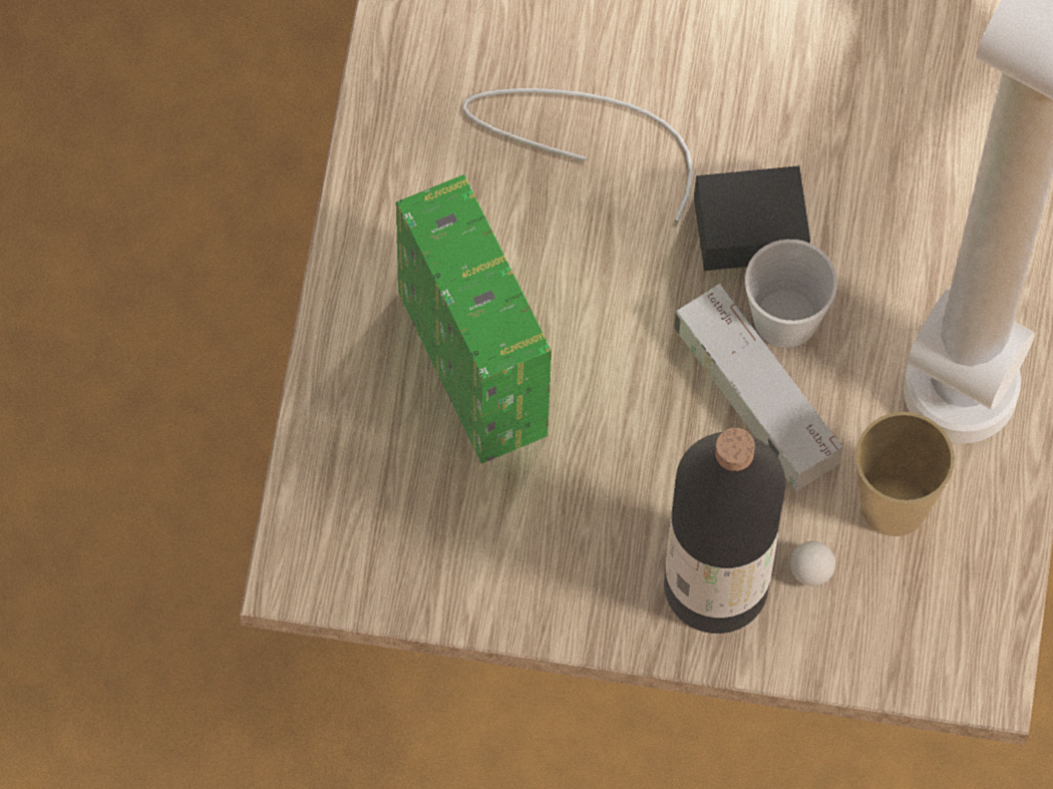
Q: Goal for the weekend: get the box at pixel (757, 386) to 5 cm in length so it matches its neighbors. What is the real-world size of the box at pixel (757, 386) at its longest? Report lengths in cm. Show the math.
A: Depth ≈ 419.3 cm
Edges: (693, 300), (823, 474)
Size in pixels = √((823 - 693)² + (474 - 300)²) = 217 px
Focal length ≈ 4960 px
Physical size = depth · size in pixels / focal length = 419.3 · 217 / 4960 = 18.3 cm
